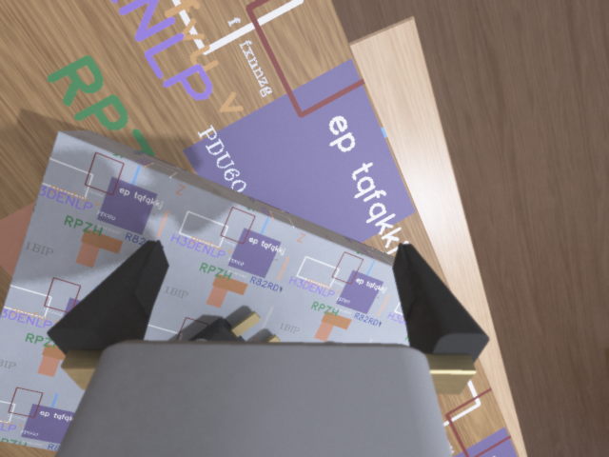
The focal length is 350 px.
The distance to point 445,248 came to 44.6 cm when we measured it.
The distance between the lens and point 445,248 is 44.6 cm.
